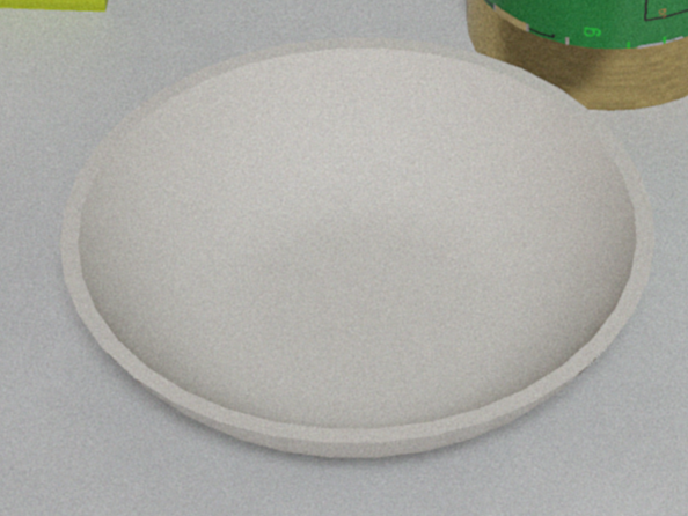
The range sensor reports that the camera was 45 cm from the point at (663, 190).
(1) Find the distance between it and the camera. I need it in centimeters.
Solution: 45 cm.
